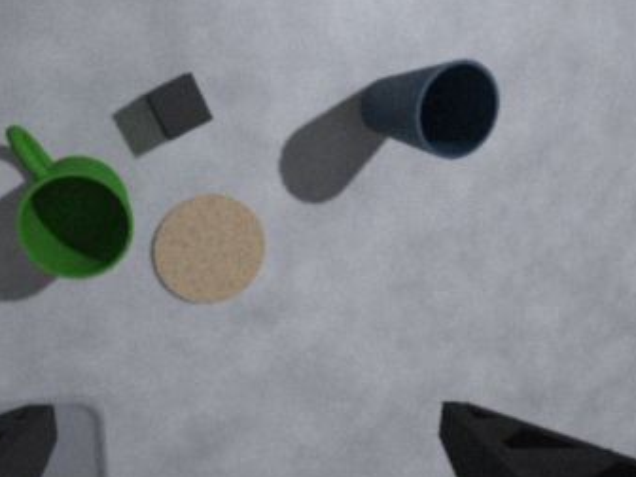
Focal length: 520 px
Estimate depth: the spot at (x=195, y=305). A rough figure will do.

approx. 46 centimetres

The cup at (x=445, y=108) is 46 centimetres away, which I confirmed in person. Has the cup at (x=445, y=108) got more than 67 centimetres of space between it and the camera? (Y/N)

N

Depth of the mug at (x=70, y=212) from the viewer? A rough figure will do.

approx. 41 centimetres

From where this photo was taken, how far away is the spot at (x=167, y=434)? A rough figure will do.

approx. 50 centimetres

